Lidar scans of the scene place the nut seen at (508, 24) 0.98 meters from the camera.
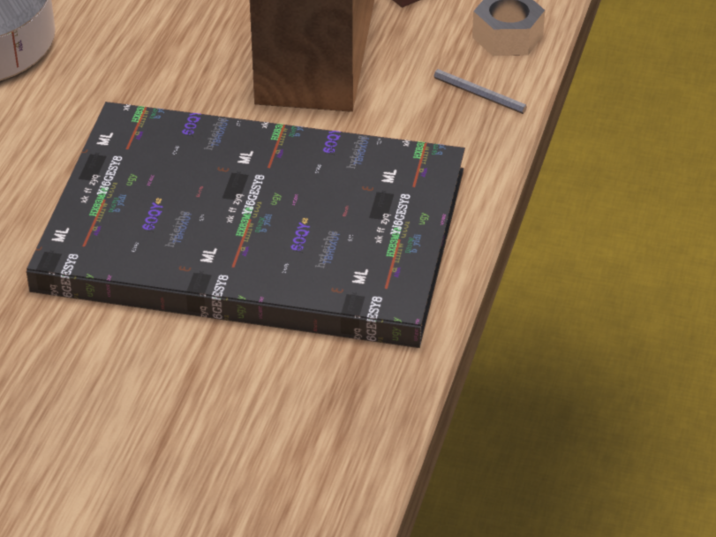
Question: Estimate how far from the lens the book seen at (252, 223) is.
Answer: 0.88 meters.

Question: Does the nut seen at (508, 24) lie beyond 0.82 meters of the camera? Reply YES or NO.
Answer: YES.

